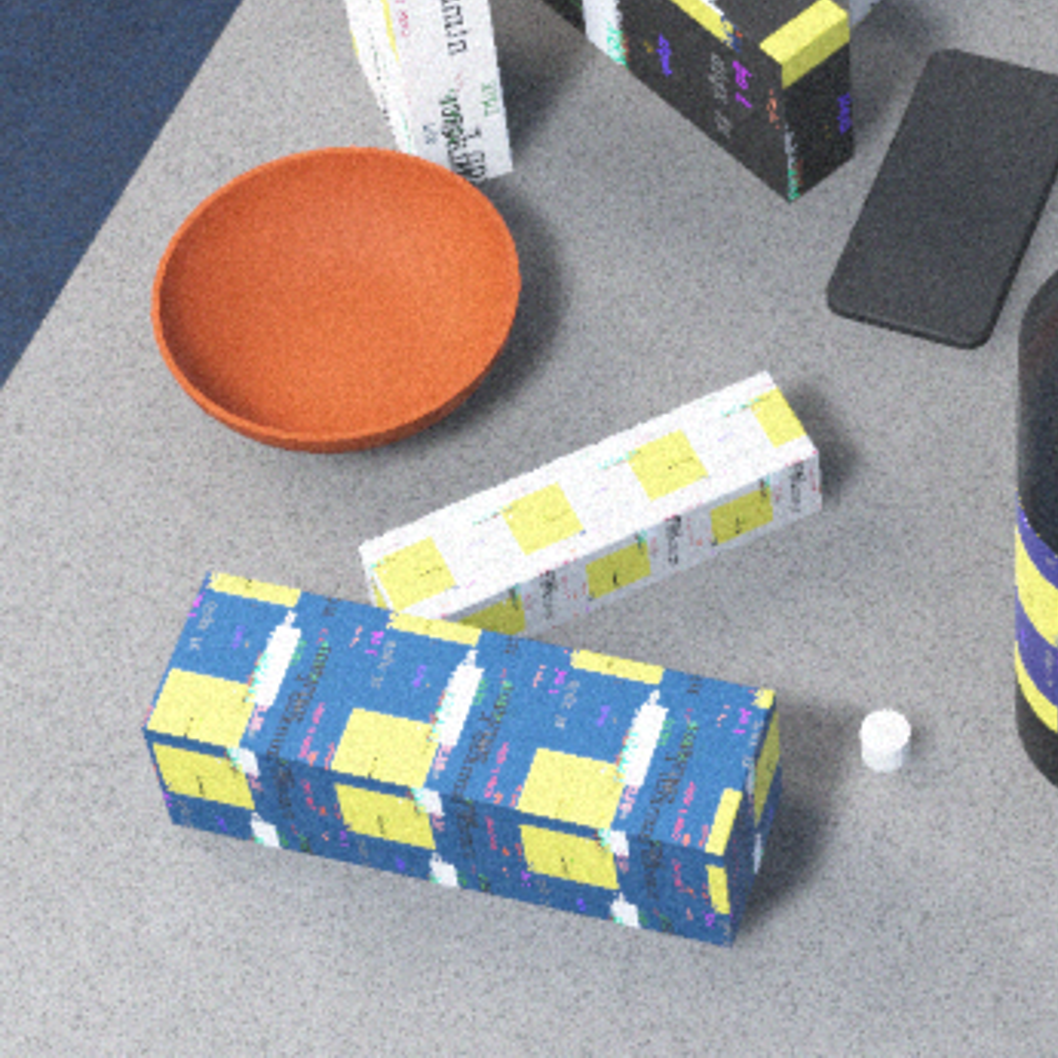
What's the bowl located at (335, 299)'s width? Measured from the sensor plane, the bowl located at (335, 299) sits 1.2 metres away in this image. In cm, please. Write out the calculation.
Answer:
Distance from the camera = 120.0 cm (from the question)
Edge pixels: (151, 300), (516, 300)
Apparent size = 516 - 151 = 365 px
Focal length ~ 4170 px
Physical size = distance from the camera * apparent size / focal length = 120.0 * 365 / 4170 = 10.5 cm
